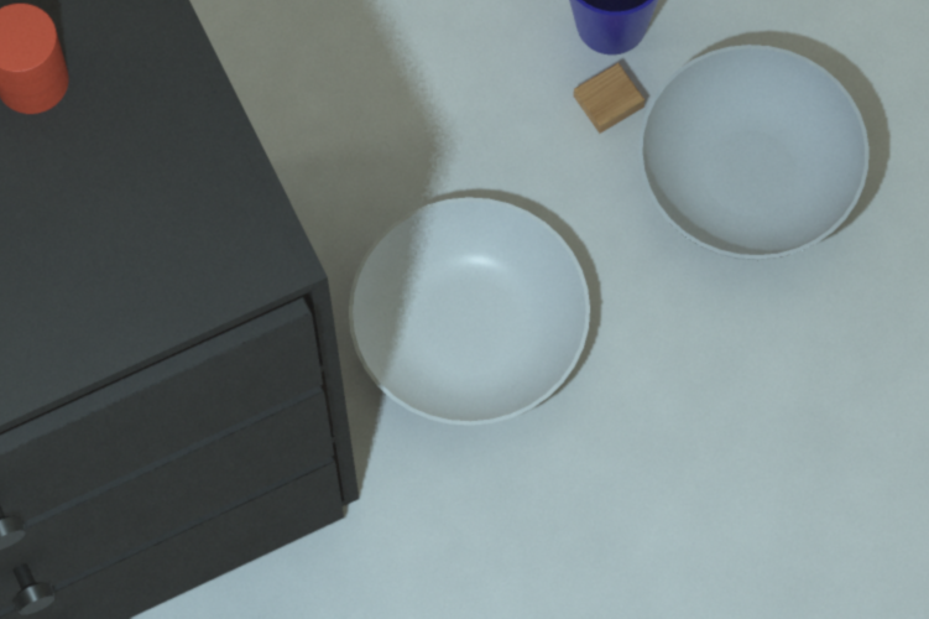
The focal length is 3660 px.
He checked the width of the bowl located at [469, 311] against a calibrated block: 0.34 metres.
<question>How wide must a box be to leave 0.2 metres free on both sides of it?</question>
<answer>0.74 metres</answer>
